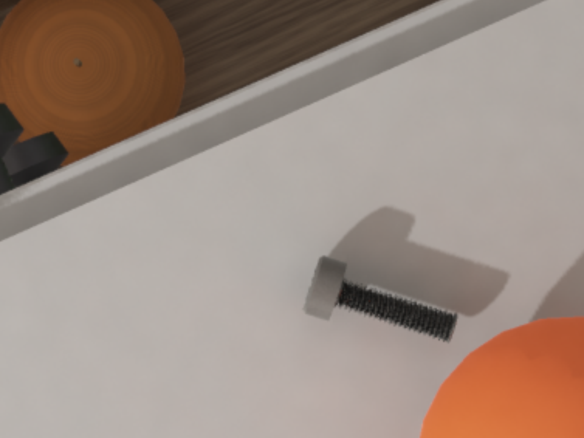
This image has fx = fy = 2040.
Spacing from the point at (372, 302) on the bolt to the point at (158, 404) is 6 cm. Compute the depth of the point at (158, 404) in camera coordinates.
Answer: 50.9 cm.
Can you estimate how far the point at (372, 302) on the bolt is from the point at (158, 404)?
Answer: 6 cm.
